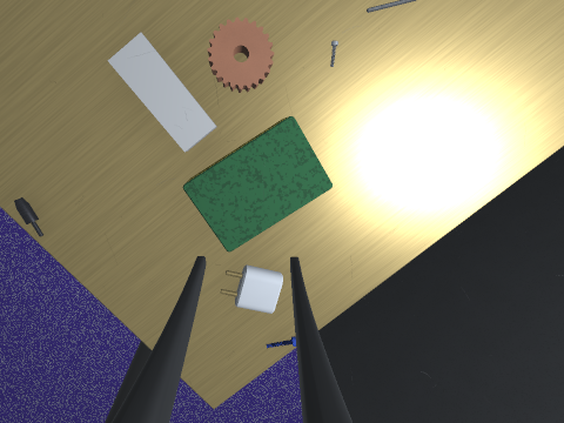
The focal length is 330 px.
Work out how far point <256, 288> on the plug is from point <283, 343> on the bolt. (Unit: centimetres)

approx. 7.4 cm

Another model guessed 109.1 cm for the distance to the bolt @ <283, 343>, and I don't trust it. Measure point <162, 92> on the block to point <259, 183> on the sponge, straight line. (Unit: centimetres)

approx. 10.2 cm

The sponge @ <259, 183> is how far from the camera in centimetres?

approx. 25.9 cm

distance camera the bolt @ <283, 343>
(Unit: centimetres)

approx. 33 cm

